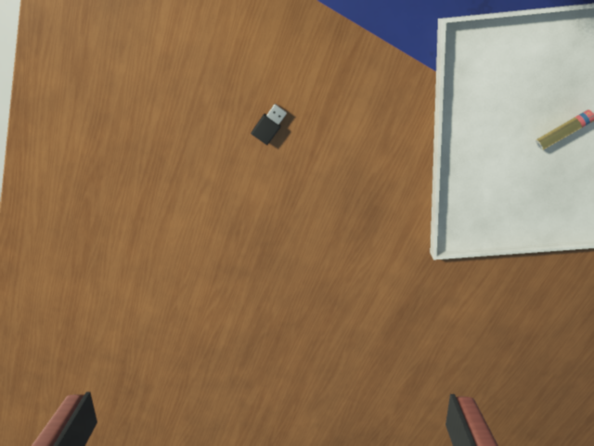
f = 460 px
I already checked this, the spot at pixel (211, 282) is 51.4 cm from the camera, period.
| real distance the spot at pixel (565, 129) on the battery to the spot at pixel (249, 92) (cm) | 29.2 |
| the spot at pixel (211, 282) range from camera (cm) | 51.4 |
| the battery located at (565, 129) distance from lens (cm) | 42.2 |
